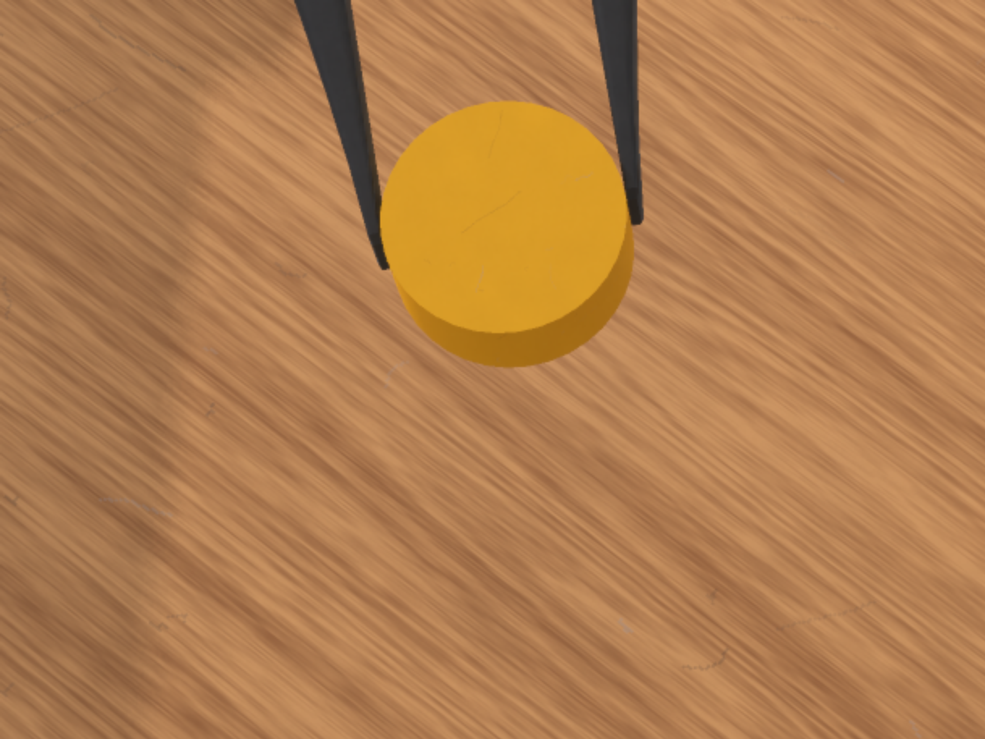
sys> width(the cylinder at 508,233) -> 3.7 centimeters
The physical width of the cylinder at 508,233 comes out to 3.7 centimeters.
